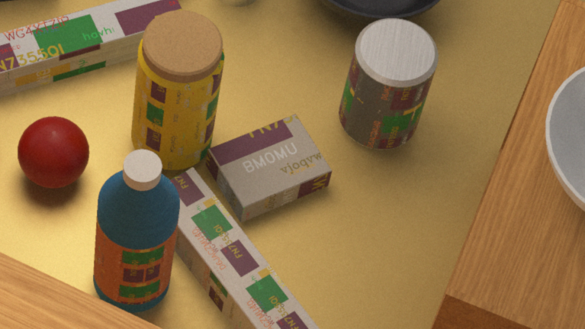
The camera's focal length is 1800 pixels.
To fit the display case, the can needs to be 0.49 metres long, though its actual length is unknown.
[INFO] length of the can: 0.13 metres
